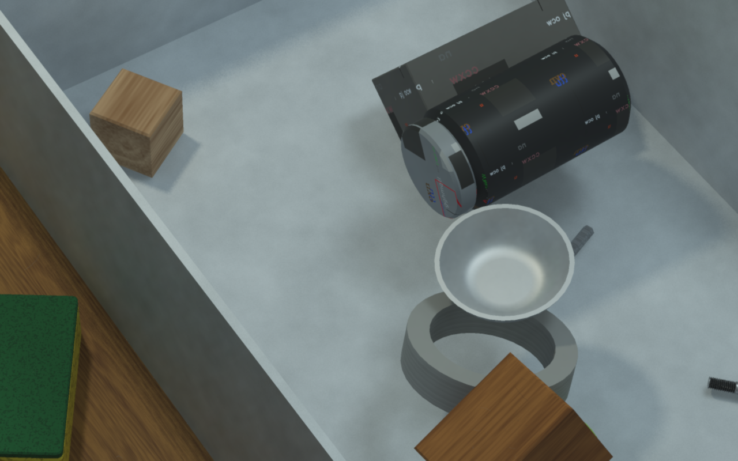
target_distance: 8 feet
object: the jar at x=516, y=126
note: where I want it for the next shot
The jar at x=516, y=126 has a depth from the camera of 4 feet.
